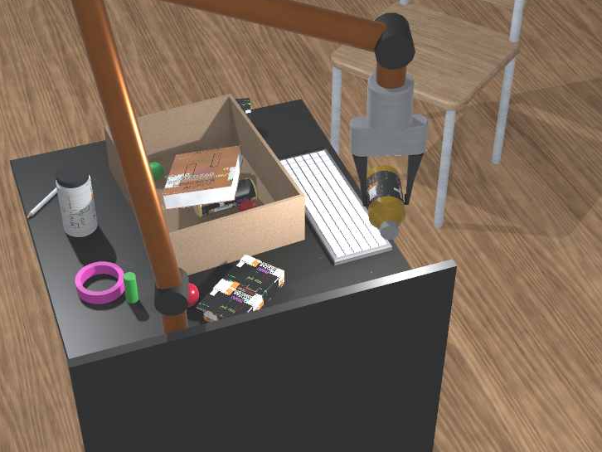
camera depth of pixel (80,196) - 7.6 feet
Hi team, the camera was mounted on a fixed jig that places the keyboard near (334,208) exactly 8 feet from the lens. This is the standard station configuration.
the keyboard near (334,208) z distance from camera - 8 feet
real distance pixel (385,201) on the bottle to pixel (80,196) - 2.4 feet
